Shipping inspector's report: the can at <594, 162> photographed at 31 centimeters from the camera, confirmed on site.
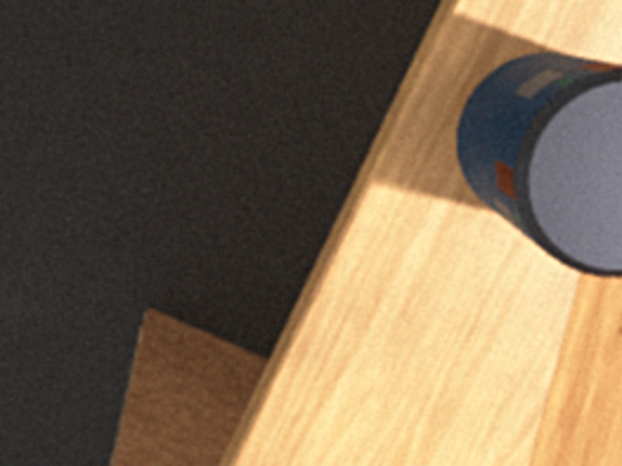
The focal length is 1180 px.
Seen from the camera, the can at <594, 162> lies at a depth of 31 centimeters.
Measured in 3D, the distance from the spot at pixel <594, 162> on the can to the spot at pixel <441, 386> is 12.3 centimeters.
